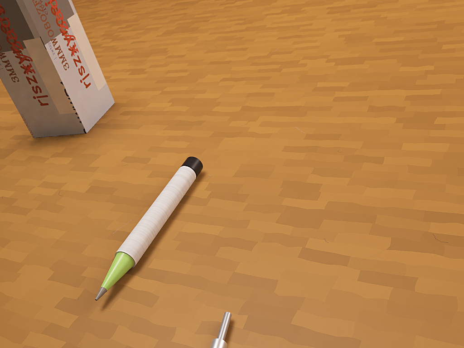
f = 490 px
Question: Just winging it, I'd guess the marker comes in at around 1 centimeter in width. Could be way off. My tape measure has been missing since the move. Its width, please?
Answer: About 1.4 centimeters

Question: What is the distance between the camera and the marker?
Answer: About 31.9 centimeters

